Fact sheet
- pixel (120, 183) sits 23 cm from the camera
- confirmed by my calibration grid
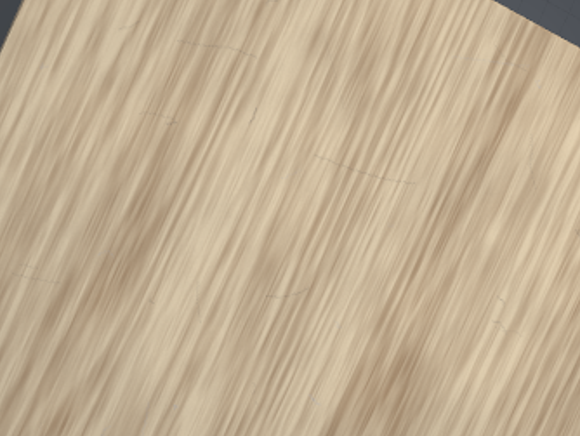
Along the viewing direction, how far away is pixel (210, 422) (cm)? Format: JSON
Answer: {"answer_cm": 22.2}
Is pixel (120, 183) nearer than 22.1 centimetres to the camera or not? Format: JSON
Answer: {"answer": false}
